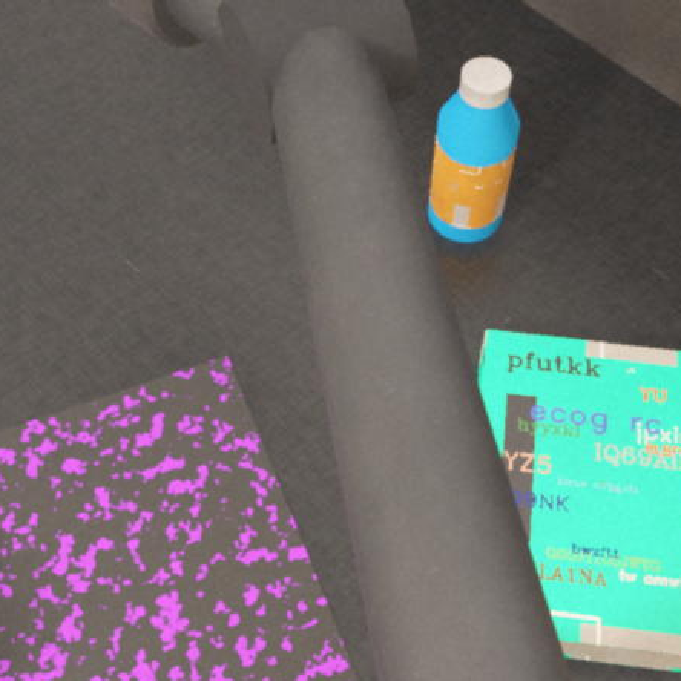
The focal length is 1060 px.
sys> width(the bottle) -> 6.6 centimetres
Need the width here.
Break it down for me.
Real span = 6.6 cm (as stated)
There's nothing to calculate: the width is 6.6 cm.
